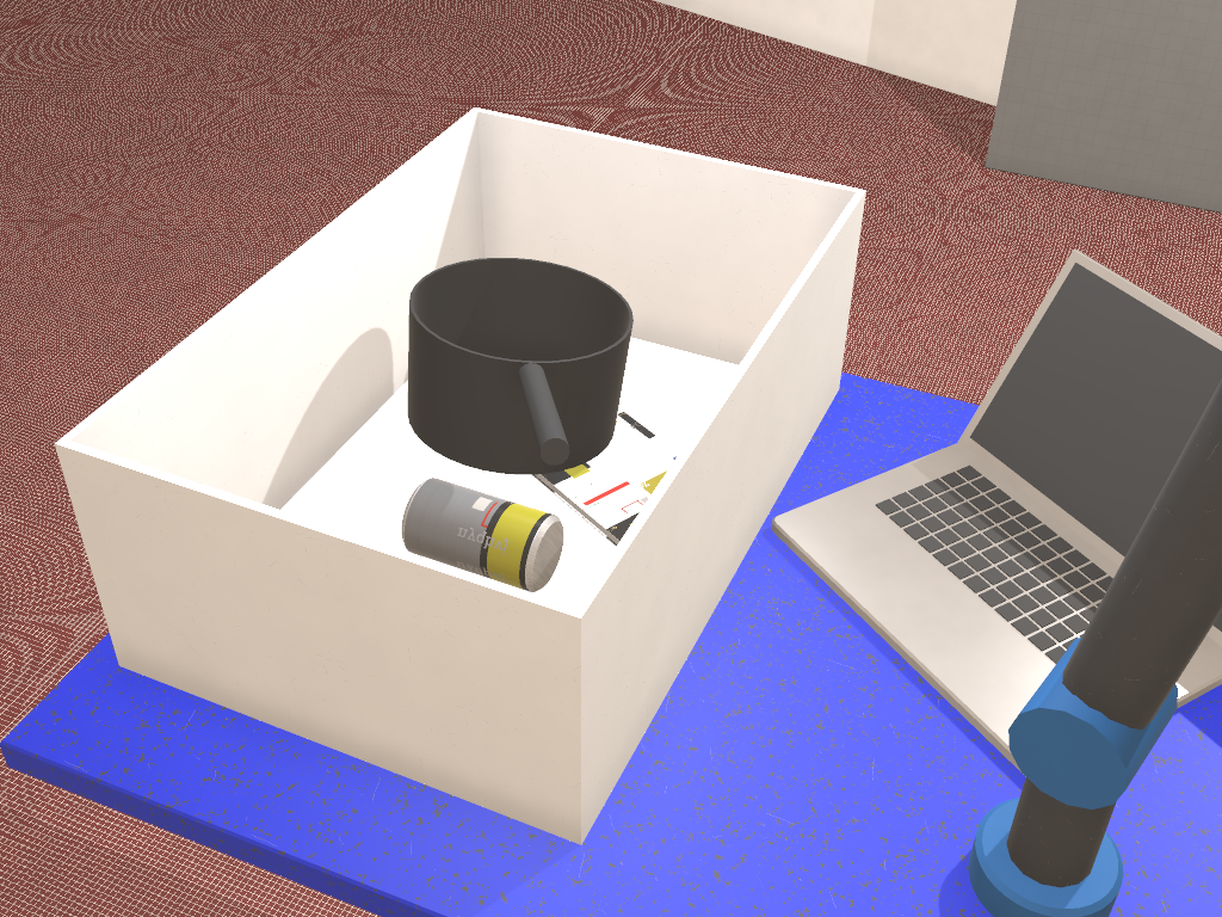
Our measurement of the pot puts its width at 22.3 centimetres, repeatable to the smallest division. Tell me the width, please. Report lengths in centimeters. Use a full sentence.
The physical width of the pot comes out to 22.3 centimetres.

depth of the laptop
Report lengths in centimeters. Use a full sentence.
The laptop has a depth from the camera of 149.3 centimetres.

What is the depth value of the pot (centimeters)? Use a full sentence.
The camera is separated from the pot by 142.1 centimetres.

